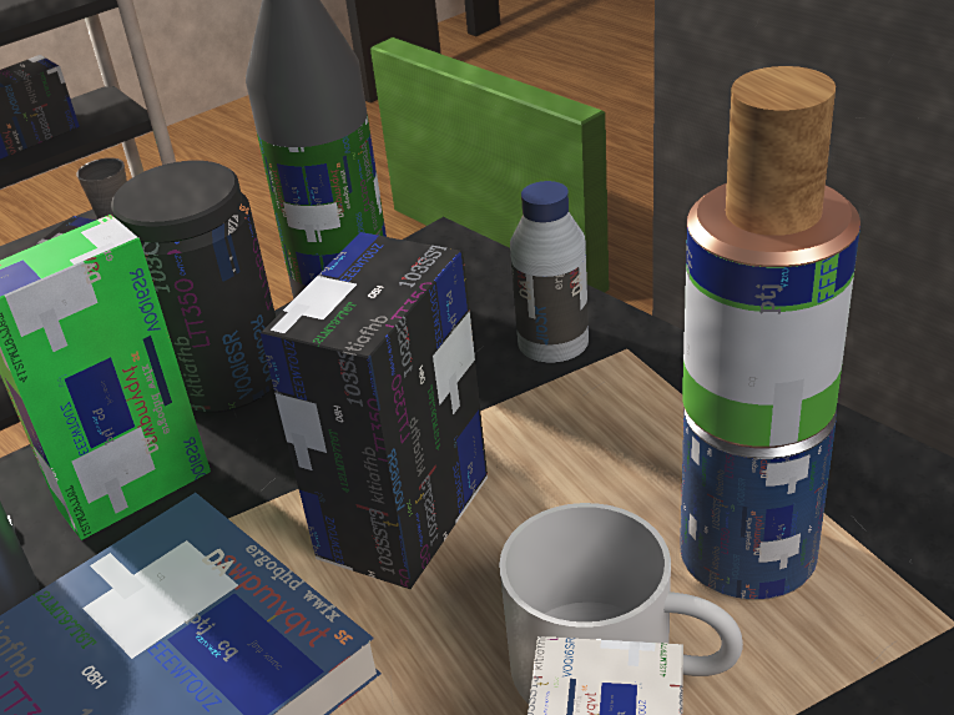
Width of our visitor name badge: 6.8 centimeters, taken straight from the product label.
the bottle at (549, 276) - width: 4.7 centimeters.
